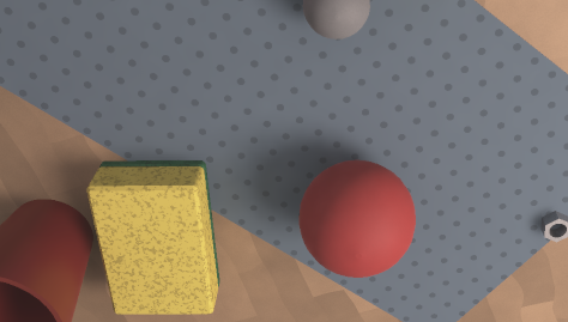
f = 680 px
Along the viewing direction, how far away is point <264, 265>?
About 45.5 centimeters.
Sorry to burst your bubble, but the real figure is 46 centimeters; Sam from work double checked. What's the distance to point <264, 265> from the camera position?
46 centimeters.
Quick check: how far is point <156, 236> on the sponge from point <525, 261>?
About 23.9 centimeters.
